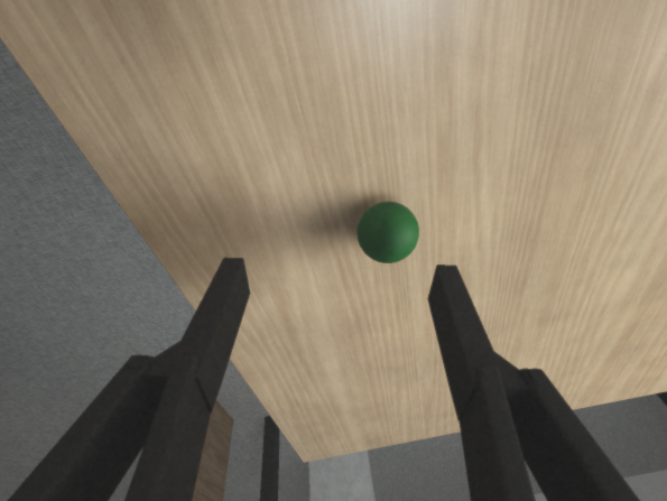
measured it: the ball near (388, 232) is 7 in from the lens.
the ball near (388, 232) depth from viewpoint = 7 in.
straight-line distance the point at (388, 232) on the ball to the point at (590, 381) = 14 in.
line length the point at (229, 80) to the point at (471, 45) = 4 in.
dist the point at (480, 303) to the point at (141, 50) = 10 in.
